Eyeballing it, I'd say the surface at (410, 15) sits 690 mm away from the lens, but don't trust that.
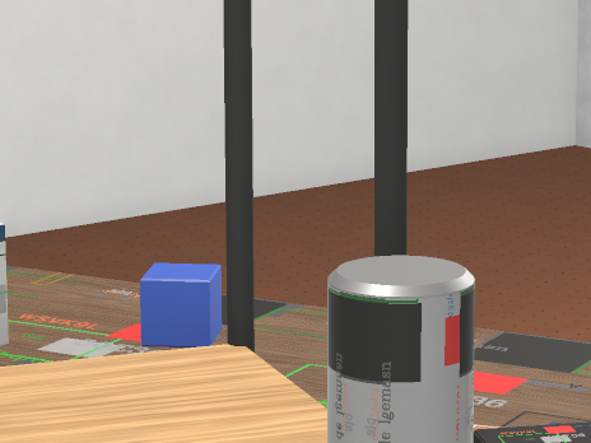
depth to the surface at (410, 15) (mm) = 4993
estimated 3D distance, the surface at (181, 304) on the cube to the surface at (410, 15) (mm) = 3609
